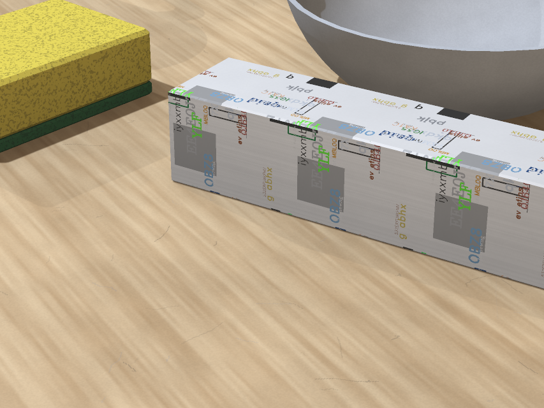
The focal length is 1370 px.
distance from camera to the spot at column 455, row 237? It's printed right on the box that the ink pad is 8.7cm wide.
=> 51.5cm
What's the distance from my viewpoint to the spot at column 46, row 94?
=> 61.7cm
